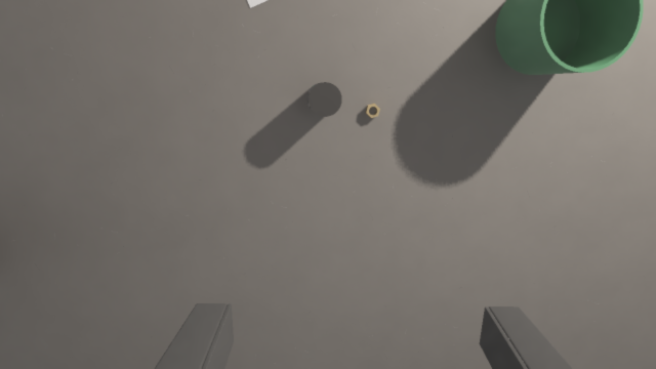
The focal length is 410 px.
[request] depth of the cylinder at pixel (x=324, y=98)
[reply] Close to 37.5 cm.
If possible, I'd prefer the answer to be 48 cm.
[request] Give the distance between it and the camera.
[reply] Somewhere near 37.5 cm.
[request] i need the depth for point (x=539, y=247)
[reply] Roughly 47.2 cm from the viewpoint.
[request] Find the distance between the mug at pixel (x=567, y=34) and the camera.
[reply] Roughly 41.4 cm.
